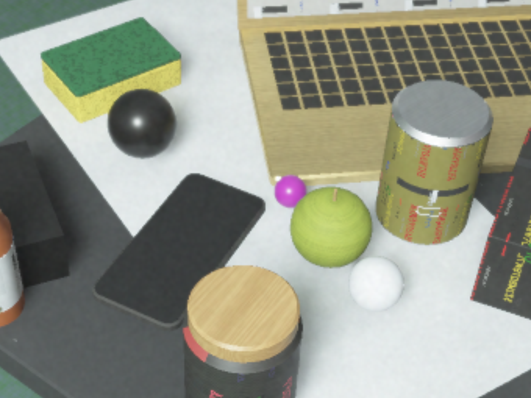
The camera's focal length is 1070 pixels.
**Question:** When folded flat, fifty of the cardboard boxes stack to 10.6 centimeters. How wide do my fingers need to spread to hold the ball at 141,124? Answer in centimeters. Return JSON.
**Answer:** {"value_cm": 5.3}

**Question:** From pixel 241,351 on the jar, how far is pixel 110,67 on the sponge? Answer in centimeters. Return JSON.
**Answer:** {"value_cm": 37.2}

